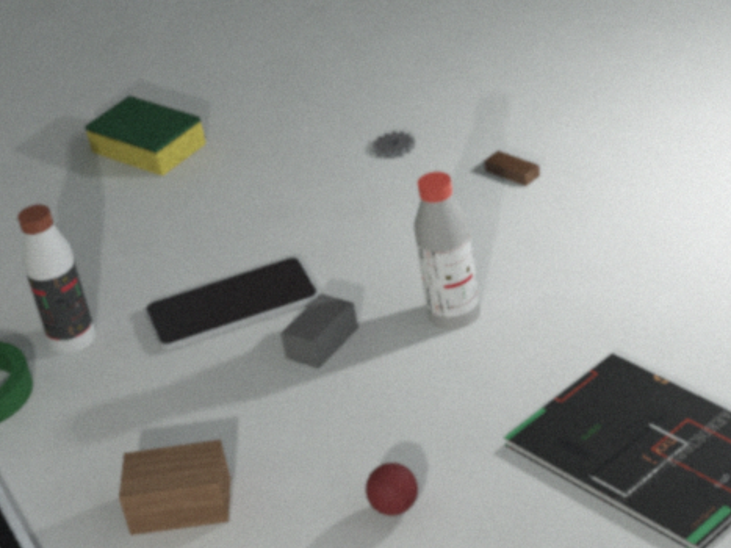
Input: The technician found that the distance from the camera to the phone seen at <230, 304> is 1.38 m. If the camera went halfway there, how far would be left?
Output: 0.69 m.
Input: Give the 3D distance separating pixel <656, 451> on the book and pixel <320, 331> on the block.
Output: 0.27 m.
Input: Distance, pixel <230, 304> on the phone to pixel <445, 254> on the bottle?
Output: 0.19 m.
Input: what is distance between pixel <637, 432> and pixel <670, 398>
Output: 0.04 m.
